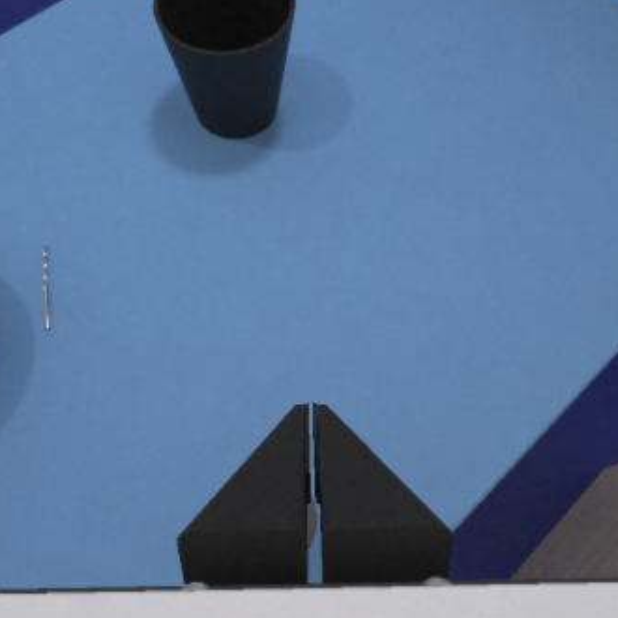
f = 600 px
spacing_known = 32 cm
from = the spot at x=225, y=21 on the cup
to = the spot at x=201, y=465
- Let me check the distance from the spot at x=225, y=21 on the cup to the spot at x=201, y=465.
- It's 32 cm.
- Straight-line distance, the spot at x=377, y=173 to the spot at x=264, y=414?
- It comes to 20.2 cm.
